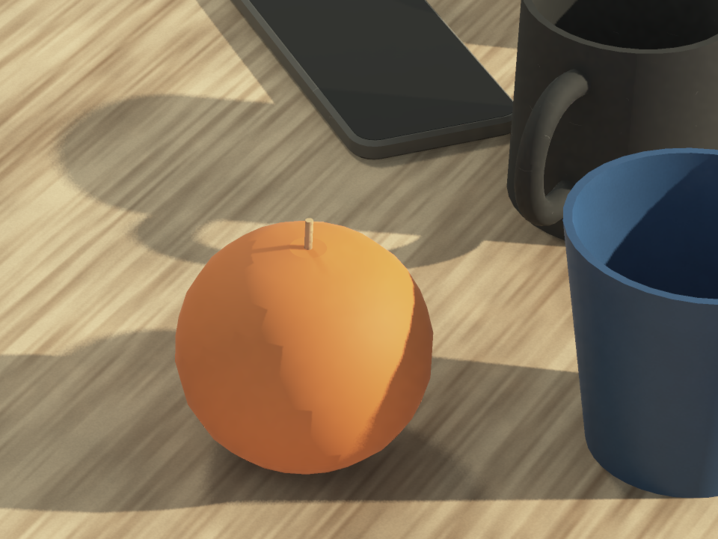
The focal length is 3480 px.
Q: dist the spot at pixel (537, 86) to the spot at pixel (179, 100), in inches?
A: 6.2 in
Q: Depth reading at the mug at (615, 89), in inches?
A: 46.8 in
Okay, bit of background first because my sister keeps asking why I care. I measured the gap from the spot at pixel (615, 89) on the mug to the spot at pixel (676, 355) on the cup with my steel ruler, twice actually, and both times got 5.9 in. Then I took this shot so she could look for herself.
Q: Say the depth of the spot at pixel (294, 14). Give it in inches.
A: 52.3 in
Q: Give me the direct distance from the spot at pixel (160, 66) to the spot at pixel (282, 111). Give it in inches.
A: 2.2 in
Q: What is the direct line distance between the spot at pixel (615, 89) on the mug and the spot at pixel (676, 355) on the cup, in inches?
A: 5.9 in
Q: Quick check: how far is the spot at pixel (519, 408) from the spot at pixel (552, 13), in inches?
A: 6.7 in
